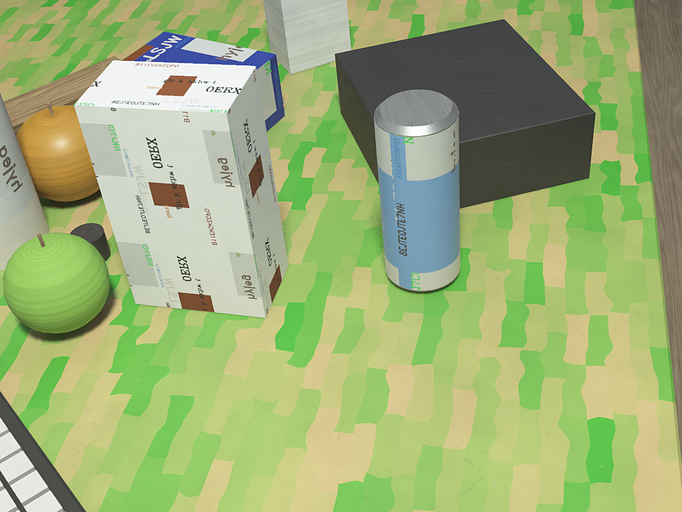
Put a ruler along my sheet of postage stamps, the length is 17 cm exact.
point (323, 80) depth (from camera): 89 cm
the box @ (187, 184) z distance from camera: 57.5 cm
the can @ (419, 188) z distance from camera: 58.3 cm
